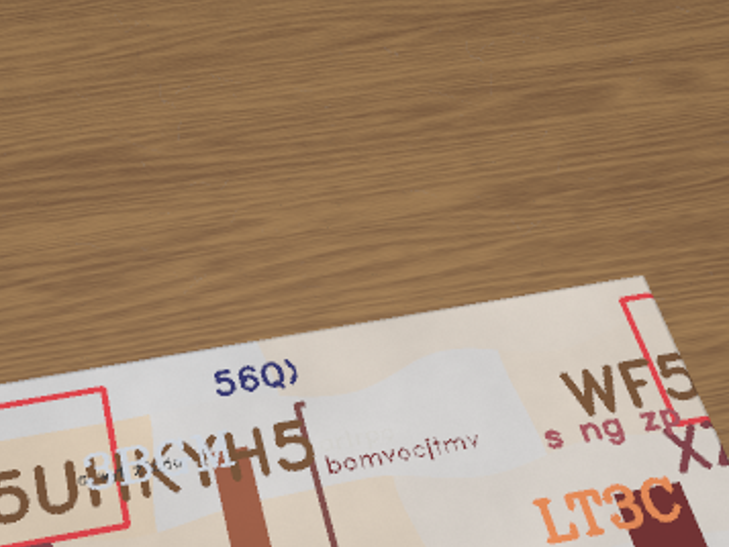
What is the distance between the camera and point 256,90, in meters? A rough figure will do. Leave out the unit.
1.63
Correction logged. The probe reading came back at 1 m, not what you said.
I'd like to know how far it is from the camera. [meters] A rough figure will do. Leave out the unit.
1
